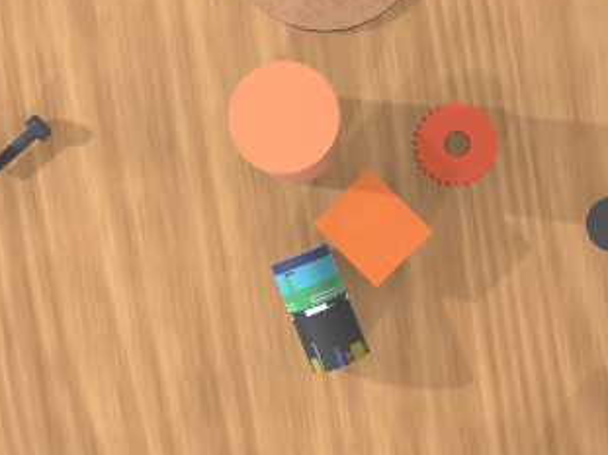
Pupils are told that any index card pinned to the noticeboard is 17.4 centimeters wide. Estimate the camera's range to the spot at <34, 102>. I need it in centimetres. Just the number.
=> 39.2
